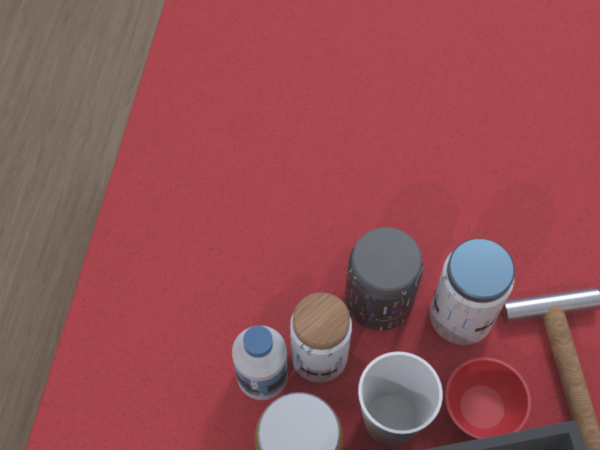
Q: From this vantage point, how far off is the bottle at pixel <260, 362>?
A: Around 93.4 cm.
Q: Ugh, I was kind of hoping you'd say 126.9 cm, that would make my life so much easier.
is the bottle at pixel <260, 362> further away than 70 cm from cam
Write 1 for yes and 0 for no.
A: 1
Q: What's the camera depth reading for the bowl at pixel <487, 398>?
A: Around 101.5 cm.
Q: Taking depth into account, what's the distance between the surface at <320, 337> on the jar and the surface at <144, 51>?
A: Around 141.5 cm.
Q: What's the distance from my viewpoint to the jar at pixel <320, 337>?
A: Around 92.2 cm.
